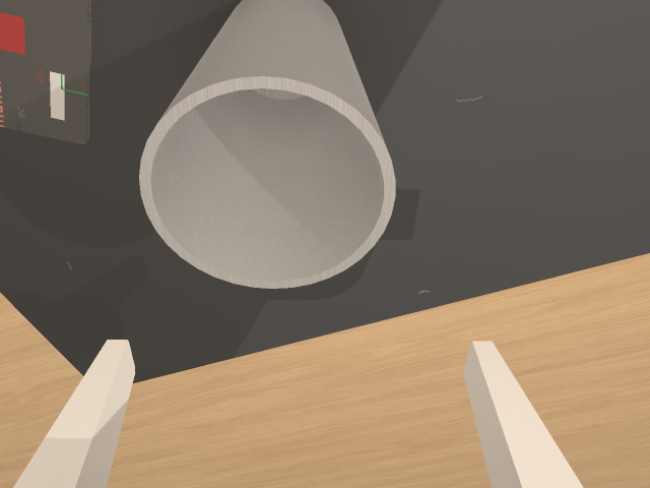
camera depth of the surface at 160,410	145 centimetres
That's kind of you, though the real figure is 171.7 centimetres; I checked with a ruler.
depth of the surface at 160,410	171.7 centimetres
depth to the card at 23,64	28.1 centimetres
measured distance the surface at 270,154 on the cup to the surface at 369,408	154.6 centimetres
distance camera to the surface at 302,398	168.3 centimetres
